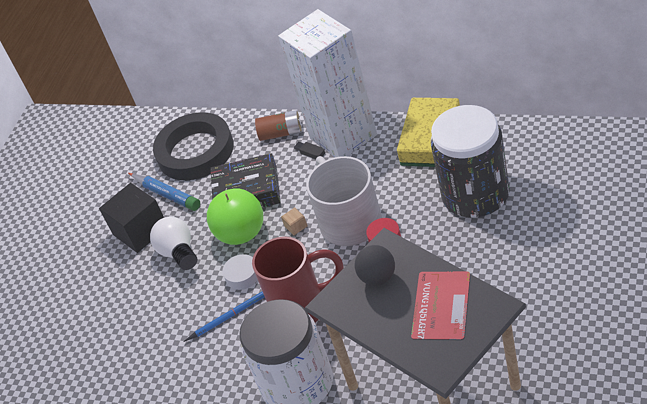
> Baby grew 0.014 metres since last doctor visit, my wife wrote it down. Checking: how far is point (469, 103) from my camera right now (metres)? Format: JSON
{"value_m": 1.946}
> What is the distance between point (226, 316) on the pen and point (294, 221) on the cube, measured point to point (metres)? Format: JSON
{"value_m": 0.157}
